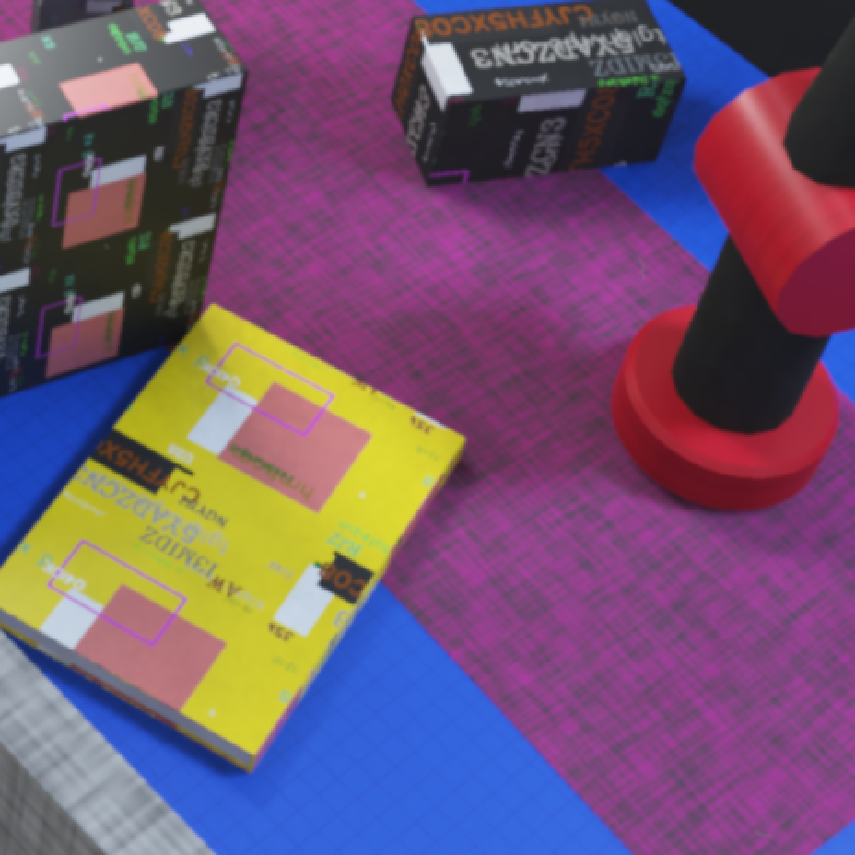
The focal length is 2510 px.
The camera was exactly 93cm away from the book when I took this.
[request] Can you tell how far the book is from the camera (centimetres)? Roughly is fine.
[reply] 93
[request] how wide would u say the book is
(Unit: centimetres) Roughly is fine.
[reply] 12
